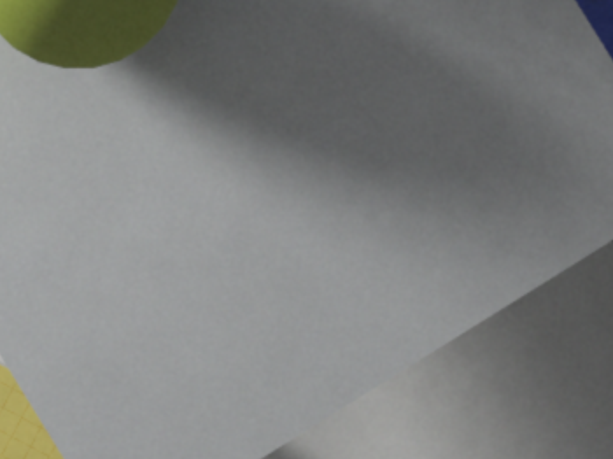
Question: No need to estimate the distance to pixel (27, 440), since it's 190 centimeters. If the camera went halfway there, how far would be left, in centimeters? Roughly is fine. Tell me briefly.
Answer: That comes to 95 centimeters.

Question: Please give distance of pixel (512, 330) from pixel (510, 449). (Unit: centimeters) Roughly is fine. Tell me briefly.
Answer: As the crow flies, pixel (512, 330) to pixel (510, 449) is 8 centimeters.

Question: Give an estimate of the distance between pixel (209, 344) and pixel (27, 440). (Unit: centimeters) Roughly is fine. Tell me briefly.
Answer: Straight-line distance, pixel (209, 344) to pixel (27, 440): 143 centimeters.

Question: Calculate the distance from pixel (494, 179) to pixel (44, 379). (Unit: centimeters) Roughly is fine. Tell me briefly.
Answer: The segment joining pixel (494, 179) and pixel (44, 379) has a length of 15 centimeters.

